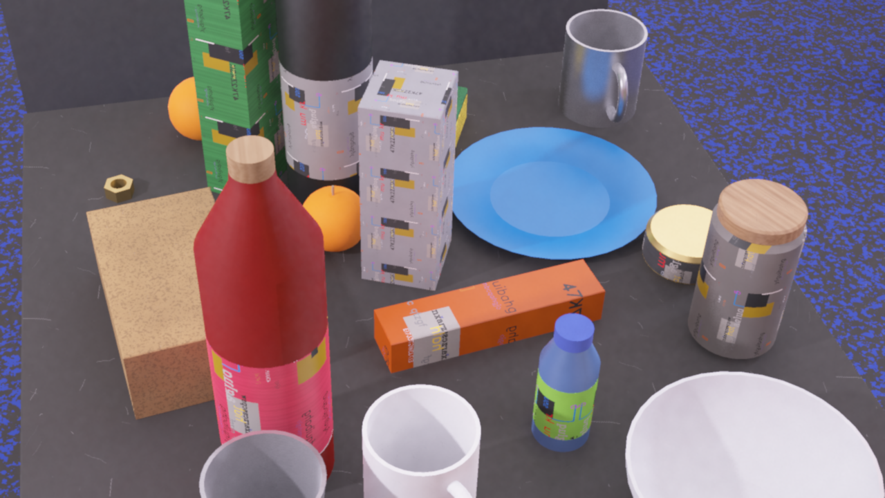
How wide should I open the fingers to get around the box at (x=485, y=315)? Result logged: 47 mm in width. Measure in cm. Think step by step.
Physical span ≈ 4.7 cm (given)
So the width is 4.7 cm.
